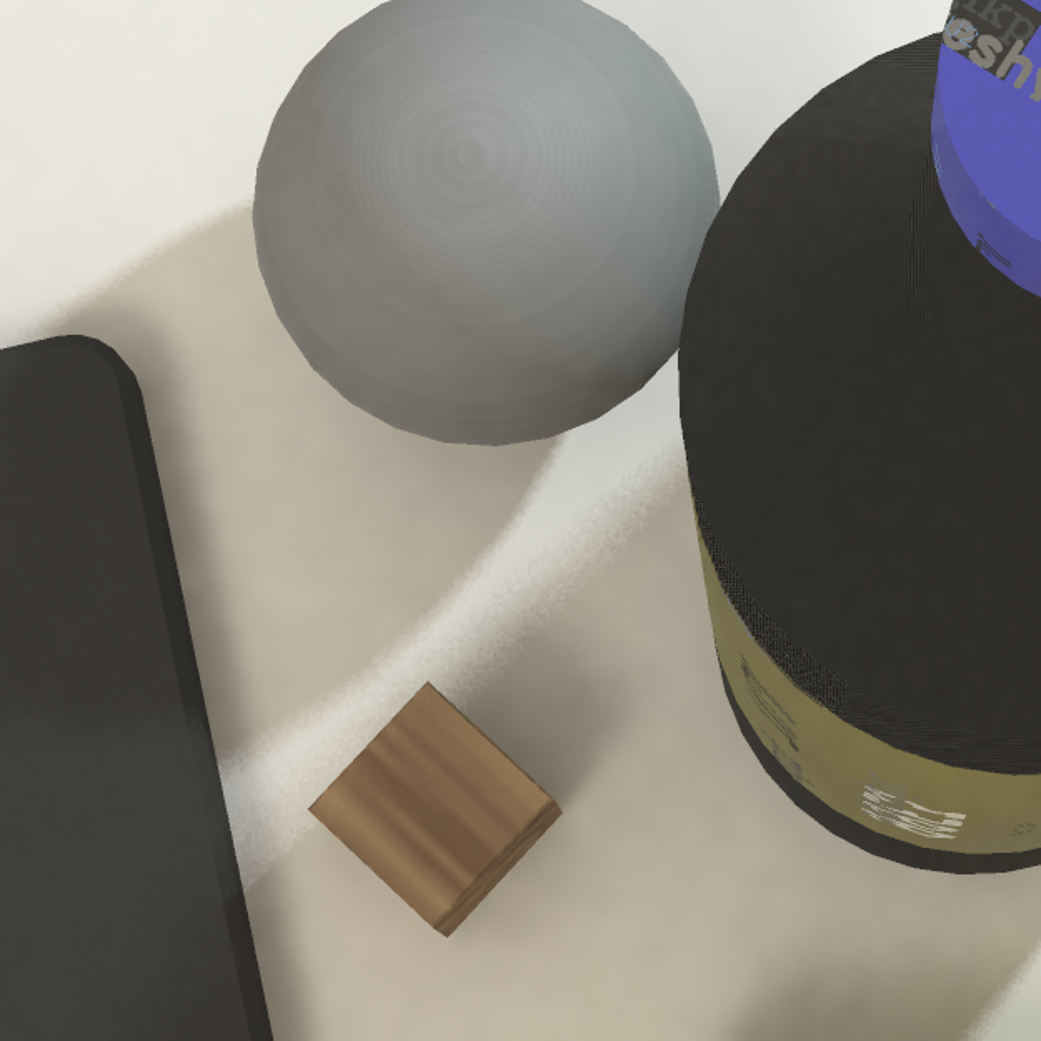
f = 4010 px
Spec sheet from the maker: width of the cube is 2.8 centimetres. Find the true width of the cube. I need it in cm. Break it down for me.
Actual size ≈ 2.8 cm (your figure)
So the width is 2.8 cm.
